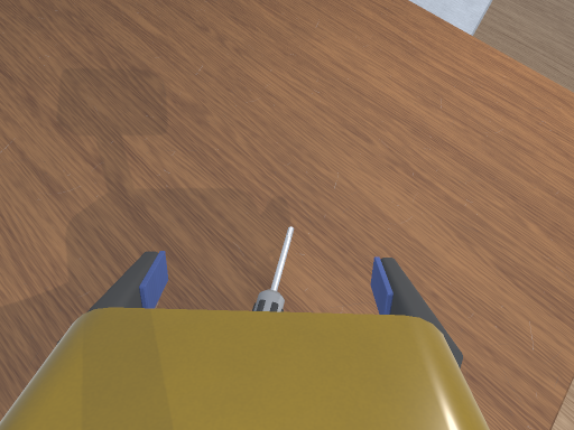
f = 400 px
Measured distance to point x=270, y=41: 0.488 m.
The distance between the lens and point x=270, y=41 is 0.488 m.
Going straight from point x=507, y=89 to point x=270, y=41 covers 0.306 m.
